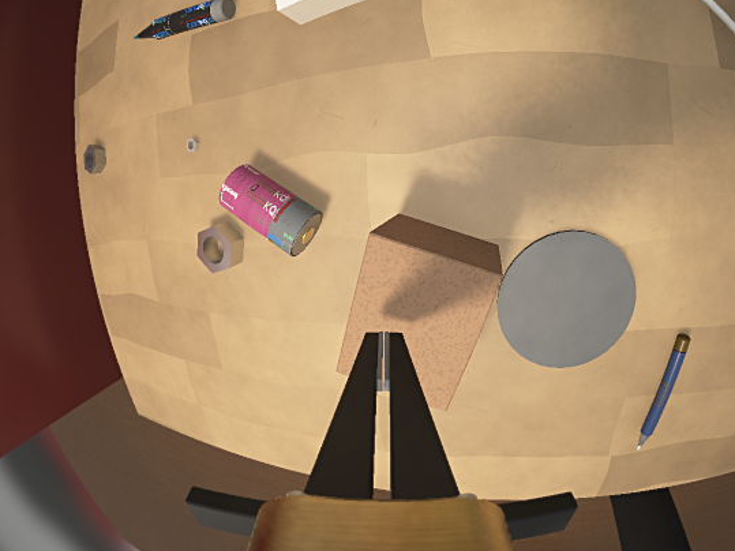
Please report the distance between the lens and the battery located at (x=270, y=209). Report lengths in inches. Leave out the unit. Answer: 8
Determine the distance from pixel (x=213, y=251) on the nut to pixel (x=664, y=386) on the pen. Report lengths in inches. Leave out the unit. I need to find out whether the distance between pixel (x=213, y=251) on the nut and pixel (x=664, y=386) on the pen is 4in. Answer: 13
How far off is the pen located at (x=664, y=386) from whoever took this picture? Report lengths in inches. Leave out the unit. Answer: 7
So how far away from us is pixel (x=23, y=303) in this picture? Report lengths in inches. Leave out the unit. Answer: 14
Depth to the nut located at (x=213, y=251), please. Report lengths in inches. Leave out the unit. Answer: 10
